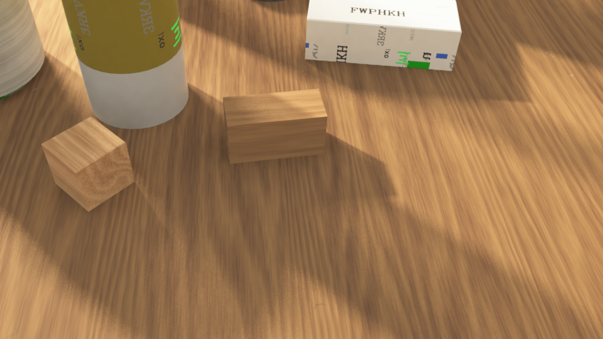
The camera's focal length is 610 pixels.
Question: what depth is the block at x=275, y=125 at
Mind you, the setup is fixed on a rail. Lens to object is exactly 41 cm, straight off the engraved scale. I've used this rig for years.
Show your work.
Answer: Depth = 41.0 cm (given)
So the depth is 41.0 cm.
